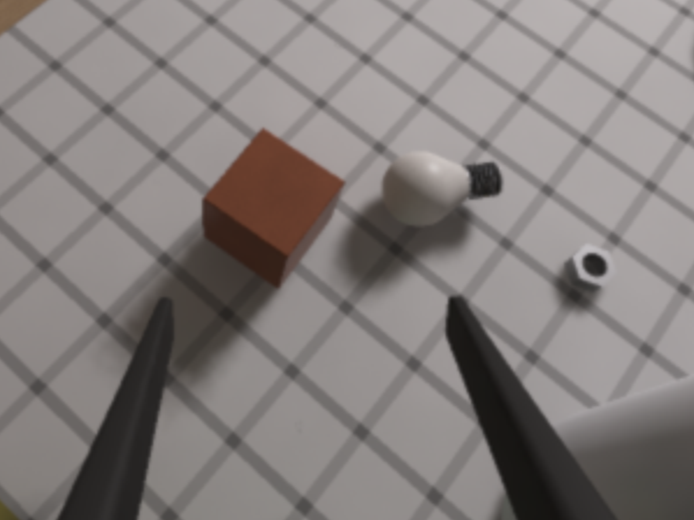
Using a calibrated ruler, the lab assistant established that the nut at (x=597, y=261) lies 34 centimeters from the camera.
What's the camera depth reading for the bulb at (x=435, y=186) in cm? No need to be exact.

31

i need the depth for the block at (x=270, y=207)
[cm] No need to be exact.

28

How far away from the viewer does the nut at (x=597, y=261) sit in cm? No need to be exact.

34

